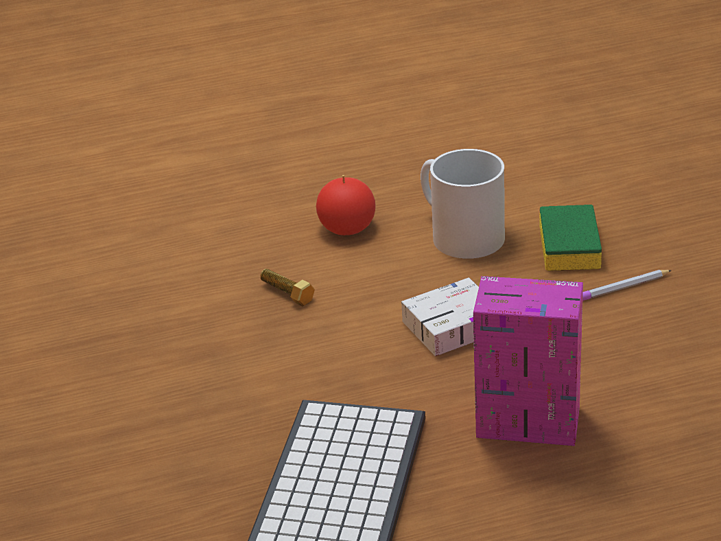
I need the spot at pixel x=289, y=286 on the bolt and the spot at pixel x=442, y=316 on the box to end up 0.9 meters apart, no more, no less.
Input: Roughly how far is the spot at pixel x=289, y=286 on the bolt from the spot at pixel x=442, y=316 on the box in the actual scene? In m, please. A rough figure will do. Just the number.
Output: 0.2
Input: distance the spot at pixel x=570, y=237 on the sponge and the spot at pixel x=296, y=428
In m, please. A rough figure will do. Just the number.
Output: 0.4
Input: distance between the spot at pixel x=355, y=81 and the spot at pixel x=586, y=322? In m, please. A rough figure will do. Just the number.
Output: 0.7
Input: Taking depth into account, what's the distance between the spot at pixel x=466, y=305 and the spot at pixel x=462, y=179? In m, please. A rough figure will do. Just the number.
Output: 0.2
